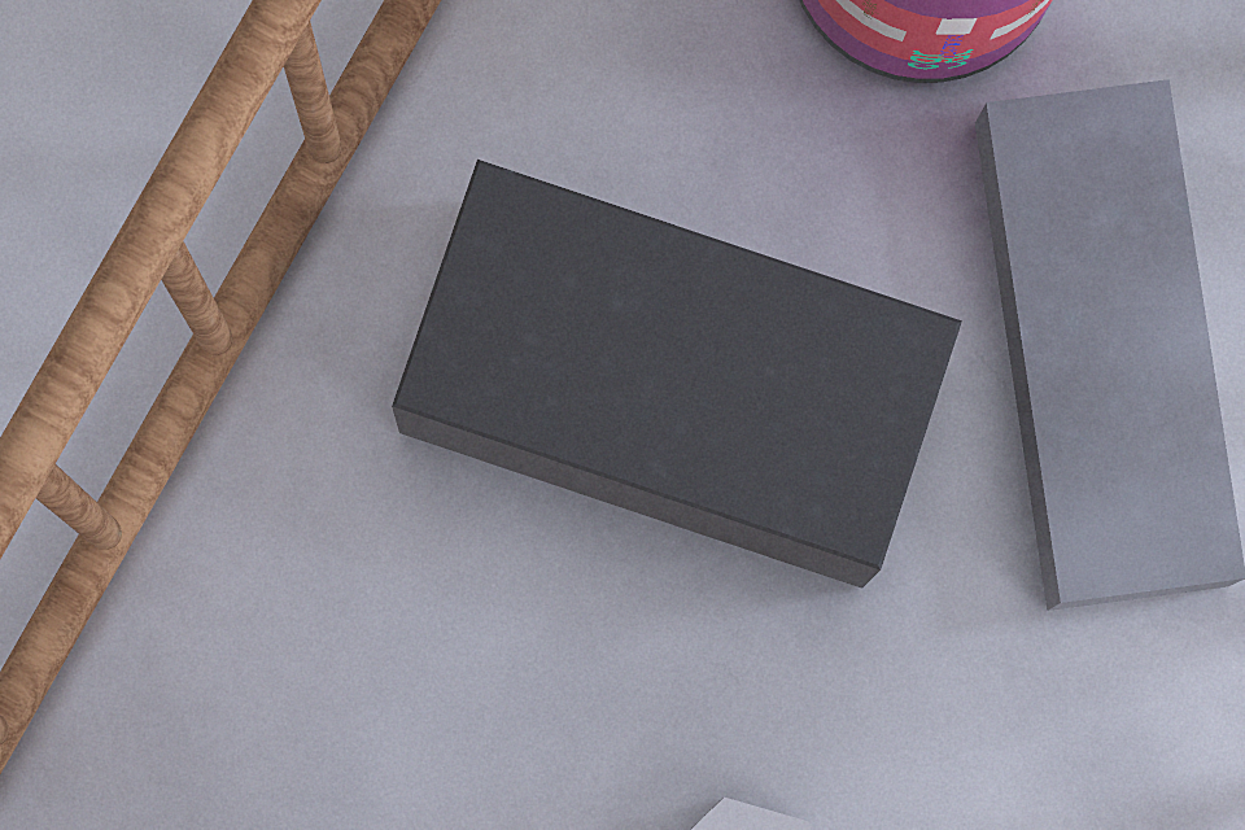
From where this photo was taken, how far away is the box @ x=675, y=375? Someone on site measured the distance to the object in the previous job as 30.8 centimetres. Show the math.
True span ≈ 10.6 cm
Edges: (431, 293), (918, 456)
Span in pixels = √((918 - 431)² + (456 - 293)²) = 514 px
Focal length ≈ 3780 px
Depth = focal length · true span / span in pixels = 3780 · 10.6 / 514 = 78.0 cm
